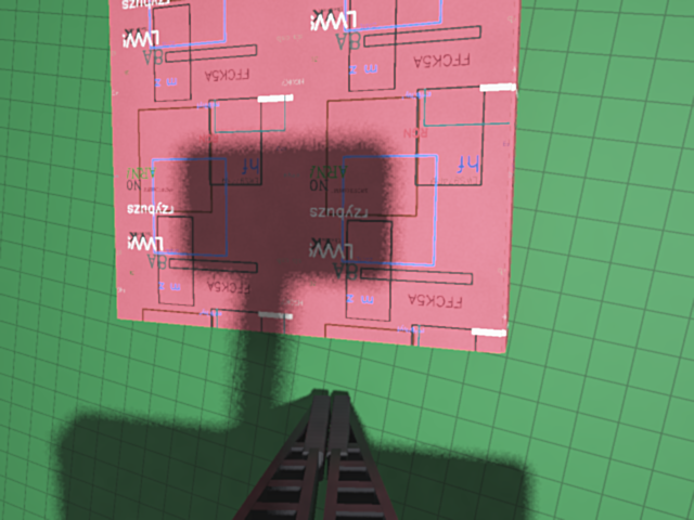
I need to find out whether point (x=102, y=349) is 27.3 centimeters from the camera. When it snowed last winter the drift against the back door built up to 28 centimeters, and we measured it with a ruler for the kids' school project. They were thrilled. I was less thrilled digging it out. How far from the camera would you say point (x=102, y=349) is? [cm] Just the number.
21.7
